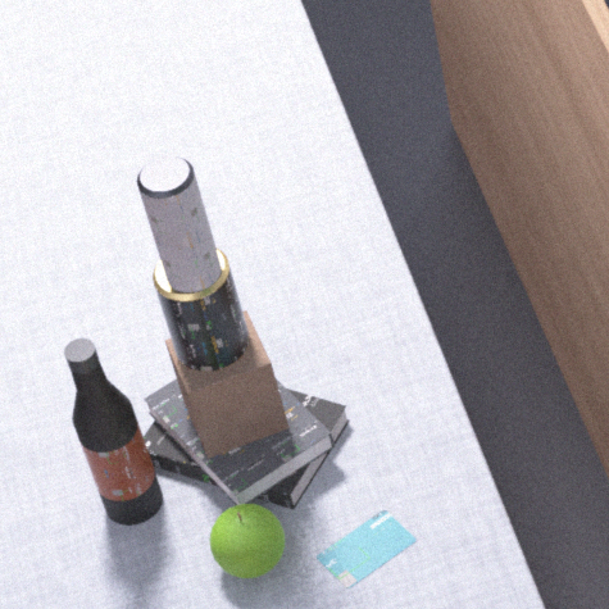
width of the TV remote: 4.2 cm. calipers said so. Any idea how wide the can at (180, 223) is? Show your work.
Depth ≈ 240.6 cm
Endpoints: (152, 232), (206, 216)
Apparent size = sqrt((206 - 152)^2 + (232 - 216)^2) = 56 px
Focal length ≈ 2640 px
Actual size = depth * apparent size / focal length = 240.6 * 56 / 2640 = 5.1 cm
